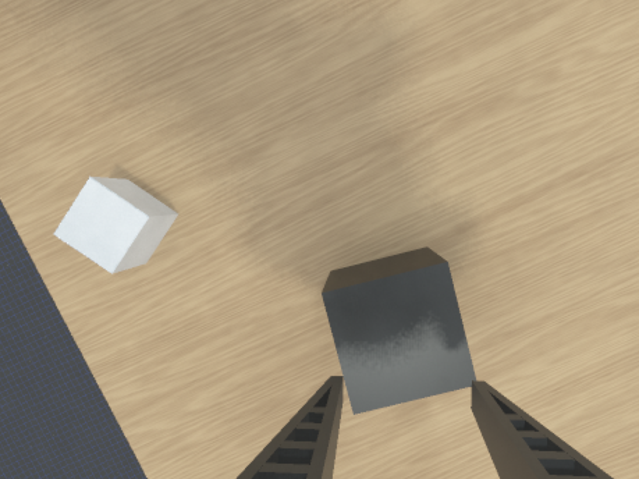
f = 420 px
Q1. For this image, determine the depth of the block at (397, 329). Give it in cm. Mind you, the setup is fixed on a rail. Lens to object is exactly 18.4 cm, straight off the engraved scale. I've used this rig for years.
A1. 18.4

